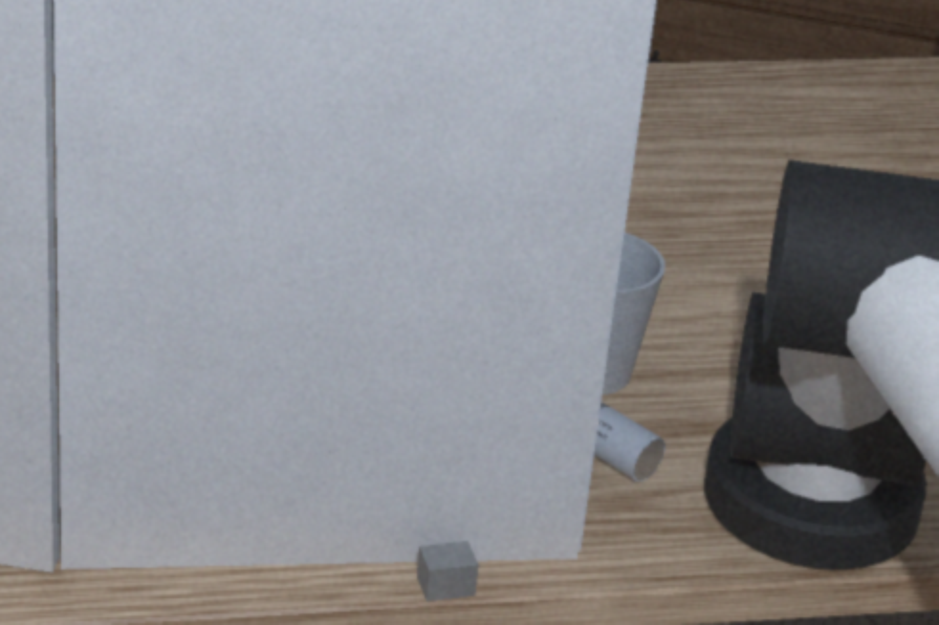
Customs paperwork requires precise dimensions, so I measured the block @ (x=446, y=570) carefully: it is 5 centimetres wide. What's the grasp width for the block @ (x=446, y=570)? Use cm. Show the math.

True span = 5.0 cm, as given
Answer: 5.0 cm
